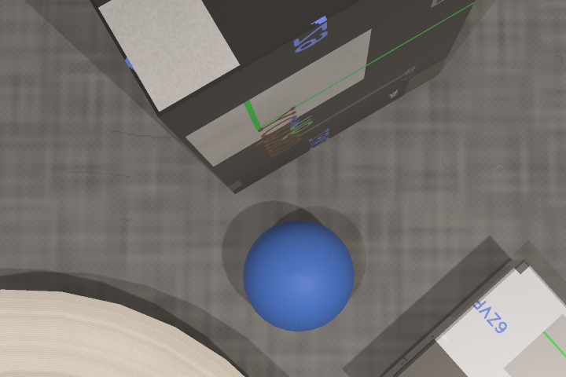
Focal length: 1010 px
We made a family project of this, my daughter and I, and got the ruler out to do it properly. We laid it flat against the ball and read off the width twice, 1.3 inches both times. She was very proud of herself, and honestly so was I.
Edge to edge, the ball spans 1.3 inches.
